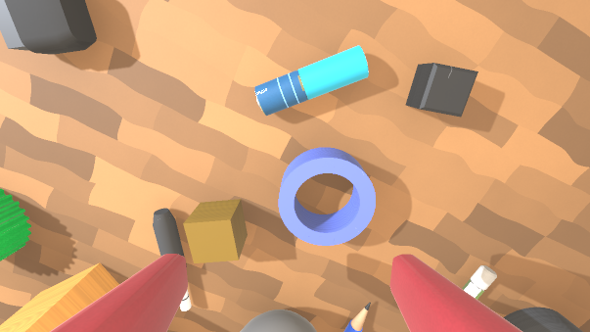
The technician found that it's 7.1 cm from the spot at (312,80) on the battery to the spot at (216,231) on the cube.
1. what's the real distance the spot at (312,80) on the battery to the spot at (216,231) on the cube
7.1 cm
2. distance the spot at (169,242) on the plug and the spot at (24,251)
Approximately 8.4 cm
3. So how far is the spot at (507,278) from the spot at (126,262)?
Approximately 19.8 cm
